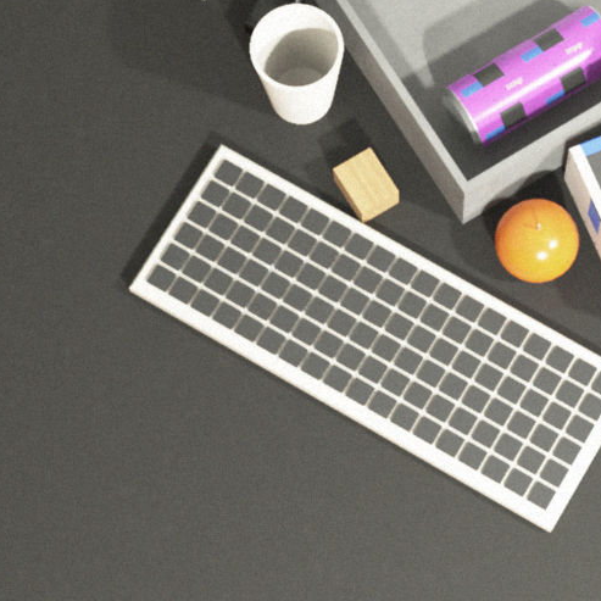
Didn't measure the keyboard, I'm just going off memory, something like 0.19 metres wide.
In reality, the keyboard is 0.13 metres wide.
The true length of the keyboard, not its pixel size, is 0.36 metres.
